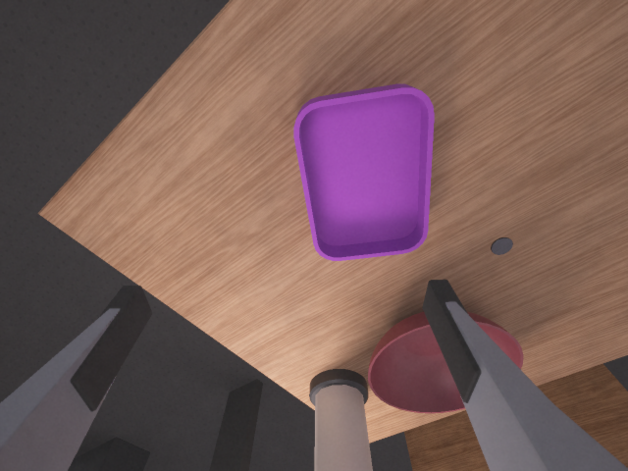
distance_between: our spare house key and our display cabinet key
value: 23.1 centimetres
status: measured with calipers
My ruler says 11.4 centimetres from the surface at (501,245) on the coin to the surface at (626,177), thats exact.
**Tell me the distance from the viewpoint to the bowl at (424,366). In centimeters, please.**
40.7

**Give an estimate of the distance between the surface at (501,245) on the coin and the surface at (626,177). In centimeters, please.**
11.4

